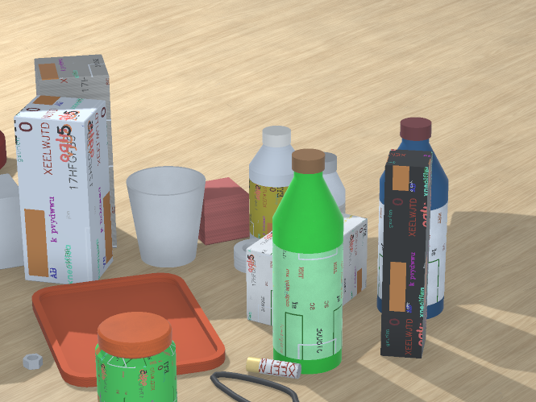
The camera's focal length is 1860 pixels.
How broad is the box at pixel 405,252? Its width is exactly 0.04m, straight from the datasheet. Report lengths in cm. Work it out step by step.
Physical size ≈ 4.0 cm (from the question)
No estimate is needed, so the answer is 4.0 cm.
